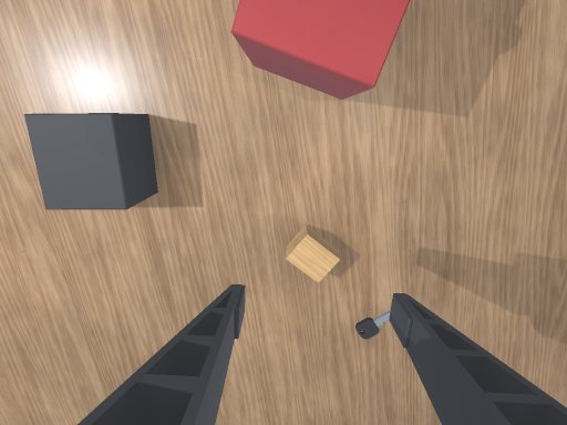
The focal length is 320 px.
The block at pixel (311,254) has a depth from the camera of 24.9 centimeters.
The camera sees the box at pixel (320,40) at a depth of 14.2 centimeters.
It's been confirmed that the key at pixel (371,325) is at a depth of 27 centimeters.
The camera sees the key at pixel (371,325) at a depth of 27 centimeters.
